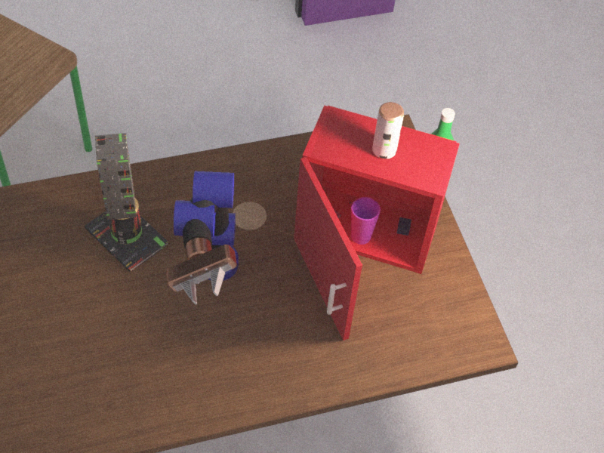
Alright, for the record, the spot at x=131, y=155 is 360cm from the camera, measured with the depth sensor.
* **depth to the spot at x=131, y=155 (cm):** 360
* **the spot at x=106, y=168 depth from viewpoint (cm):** 215
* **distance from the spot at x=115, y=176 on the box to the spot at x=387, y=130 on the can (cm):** 60
